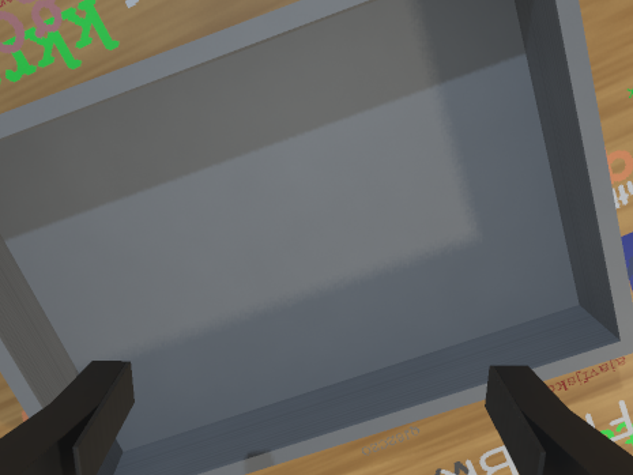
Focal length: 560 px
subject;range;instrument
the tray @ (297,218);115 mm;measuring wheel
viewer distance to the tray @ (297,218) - 115 mm
